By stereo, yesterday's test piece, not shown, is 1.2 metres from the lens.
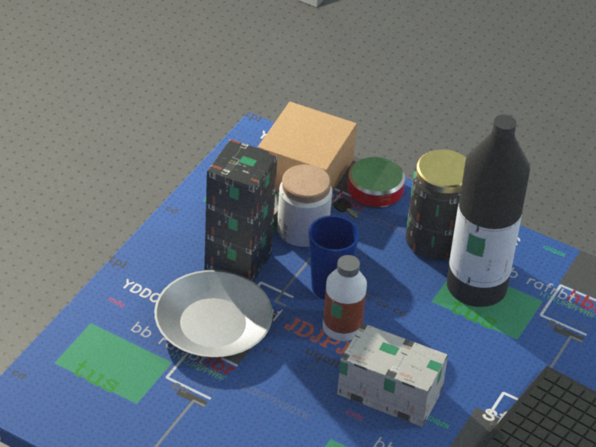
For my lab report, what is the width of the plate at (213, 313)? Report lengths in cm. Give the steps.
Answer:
Distance from the camera ≈ 253.8 cm
Edge pixels: (155, 313), (272, 313)
Span in the image = 272 − 155 = 117 px
Focal length ≈ 1820 px
Physical span = distance from the camera × span in the image / focal length = 253.8 × 117 / 1820 = 16.3 cm
